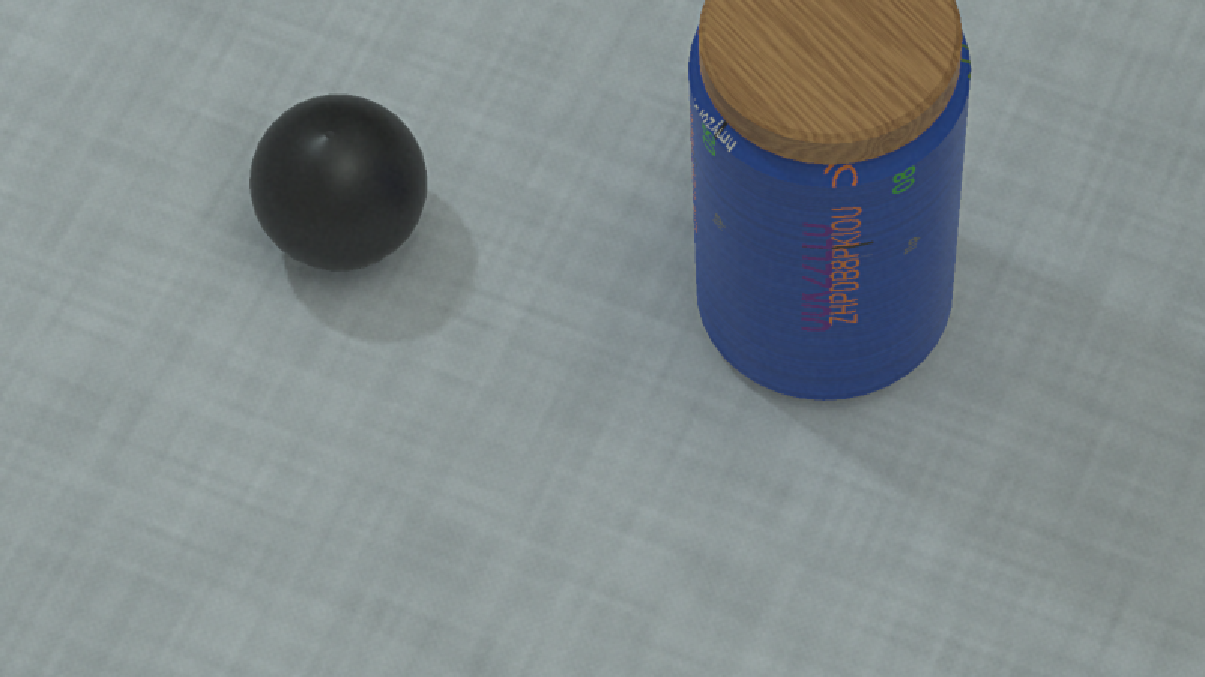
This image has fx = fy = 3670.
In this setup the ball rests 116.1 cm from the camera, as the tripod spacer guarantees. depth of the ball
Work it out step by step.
Distance ≈ 116.1 cm (as stated)
Answer: 116.1 cm
